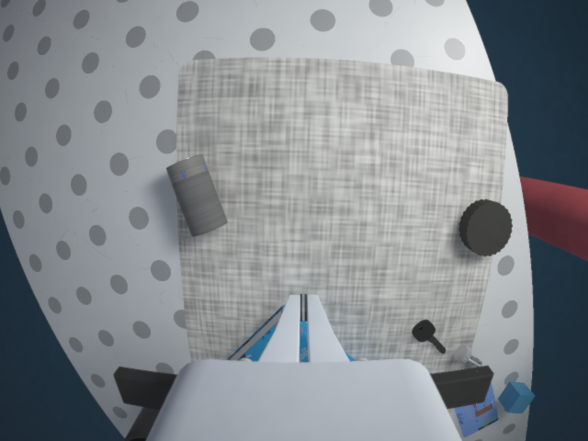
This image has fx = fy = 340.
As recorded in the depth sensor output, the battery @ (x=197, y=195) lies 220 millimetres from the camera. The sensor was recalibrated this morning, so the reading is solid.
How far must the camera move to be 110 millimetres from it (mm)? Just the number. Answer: 110
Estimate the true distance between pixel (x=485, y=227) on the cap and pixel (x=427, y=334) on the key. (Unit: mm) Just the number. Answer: 104
